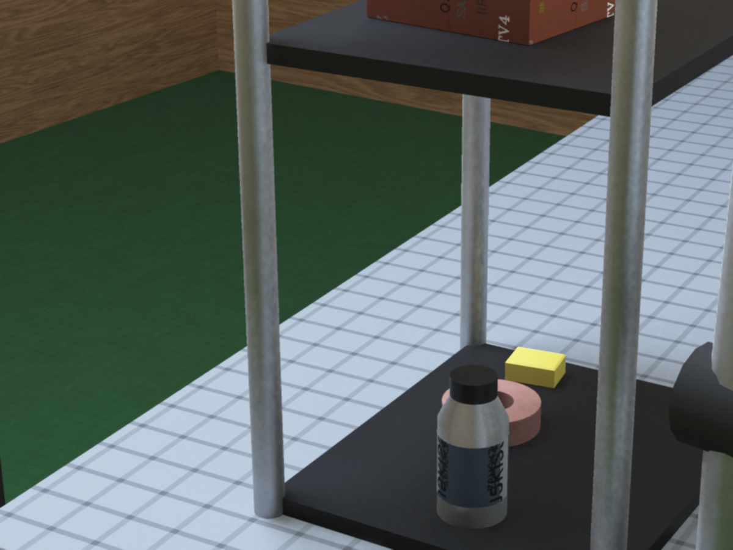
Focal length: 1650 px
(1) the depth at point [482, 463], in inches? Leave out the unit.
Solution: 40.3
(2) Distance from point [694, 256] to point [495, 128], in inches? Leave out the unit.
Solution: 140.7
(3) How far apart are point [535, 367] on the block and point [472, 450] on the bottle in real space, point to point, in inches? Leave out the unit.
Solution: 8.4
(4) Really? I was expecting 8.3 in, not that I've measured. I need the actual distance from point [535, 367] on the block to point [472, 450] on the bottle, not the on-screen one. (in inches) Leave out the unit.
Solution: 8.4
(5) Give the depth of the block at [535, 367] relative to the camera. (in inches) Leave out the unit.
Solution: 48.1
